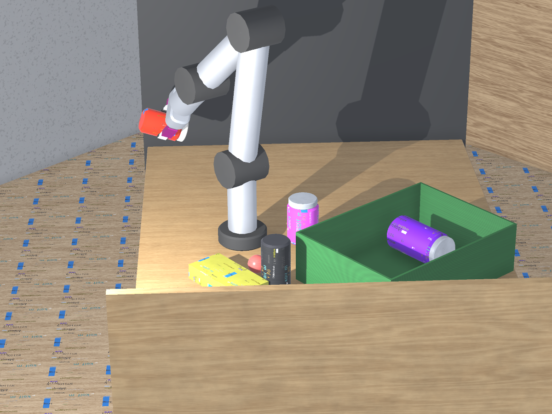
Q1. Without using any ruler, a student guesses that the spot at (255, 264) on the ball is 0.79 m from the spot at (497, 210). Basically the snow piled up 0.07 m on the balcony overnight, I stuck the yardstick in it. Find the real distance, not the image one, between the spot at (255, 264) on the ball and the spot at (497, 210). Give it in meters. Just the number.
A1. 2.59

